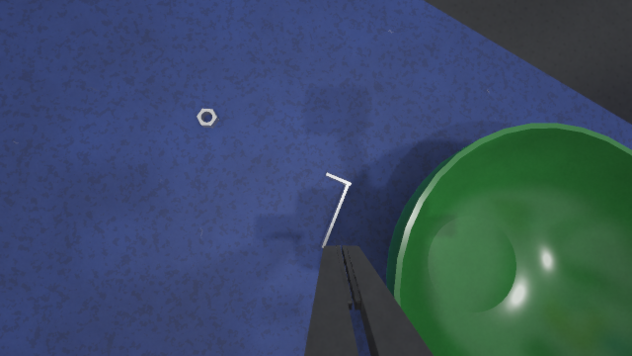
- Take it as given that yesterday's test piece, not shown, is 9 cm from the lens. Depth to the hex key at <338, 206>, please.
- The camera is 20 cm from the hex key at <338, 206>.
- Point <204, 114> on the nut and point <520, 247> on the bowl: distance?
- The distance is about 28 cm.
